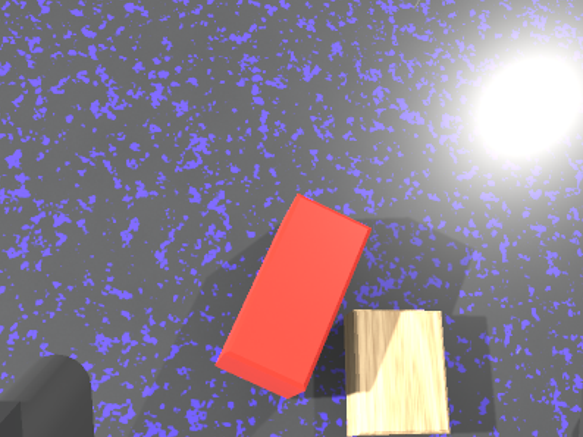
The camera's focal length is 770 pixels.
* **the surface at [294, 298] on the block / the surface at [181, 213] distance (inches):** 2.3
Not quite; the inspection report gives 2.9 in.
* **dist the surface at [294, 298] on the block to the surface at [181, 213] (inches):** 2.9
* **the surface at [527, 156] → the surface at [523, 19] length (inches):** 3.1
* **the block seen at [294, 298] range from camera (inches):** 11.6
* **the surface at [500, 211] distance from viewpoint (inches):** 14.4
